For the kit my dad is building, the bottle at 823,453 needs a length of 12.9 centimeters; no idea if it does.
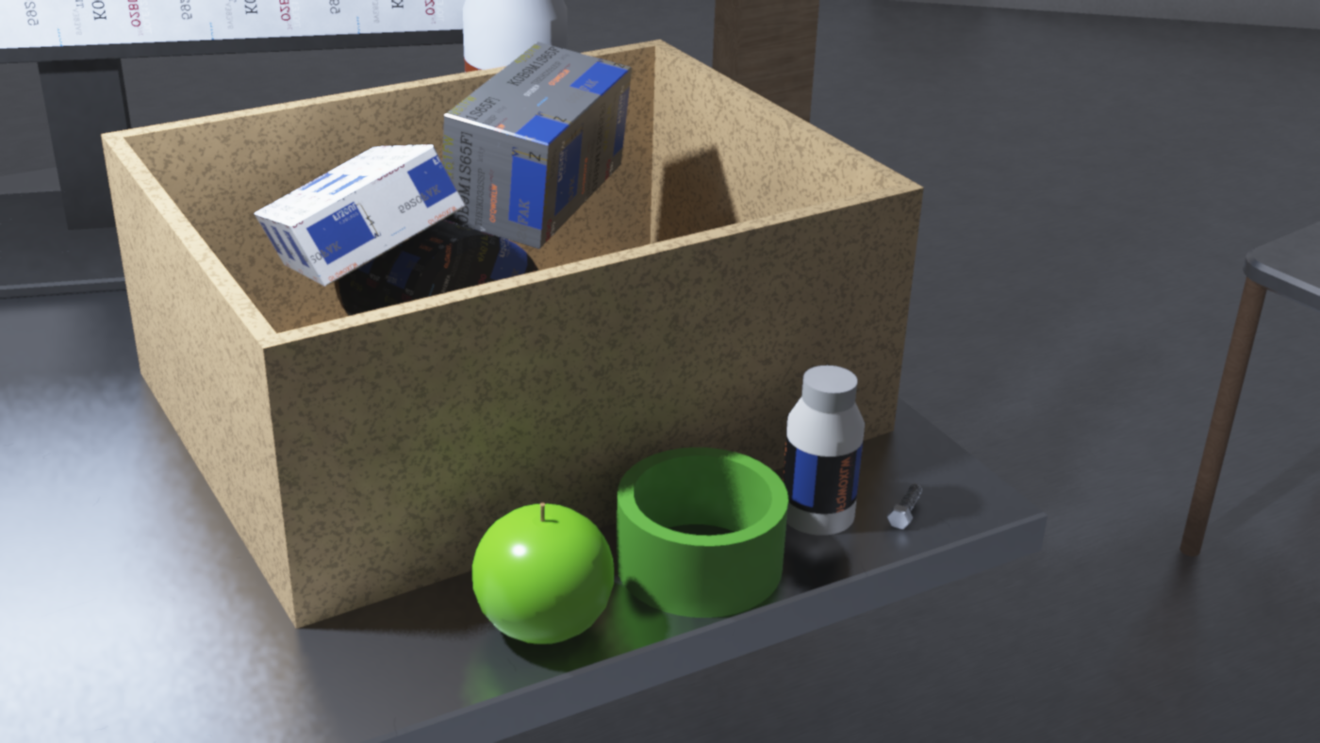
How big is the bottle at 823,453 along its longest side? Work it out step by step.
Distance ≈ 88.5 cm
Edge pixels: (815, 533), (831, 366)
Size in the image = √((831 - 815)² + (533 - 366)²) = 168 px
Focal length ≈ 1550 px
Physical size = distance × size in the image / focal length = 88.5 × 168 / 1550 = 9.6 cm
